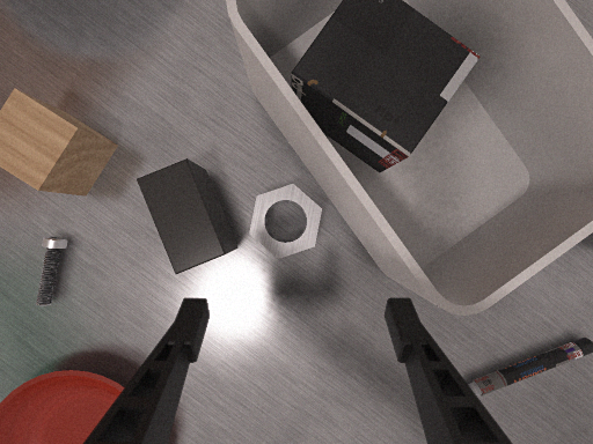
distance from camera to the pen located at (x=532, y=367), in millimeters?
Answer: Maybe 198 millimetres.
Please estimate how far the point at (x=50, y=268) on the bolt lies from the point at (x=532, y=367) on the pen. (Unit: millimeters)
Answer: The distance is about 302 millimetres.
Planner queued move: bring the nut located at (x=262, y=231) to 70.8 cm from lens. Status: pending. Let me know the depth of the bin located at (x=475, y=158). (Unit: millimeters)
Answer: About 203 millimetres.
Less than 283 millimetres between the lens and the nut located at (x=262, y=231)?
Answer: Yep.
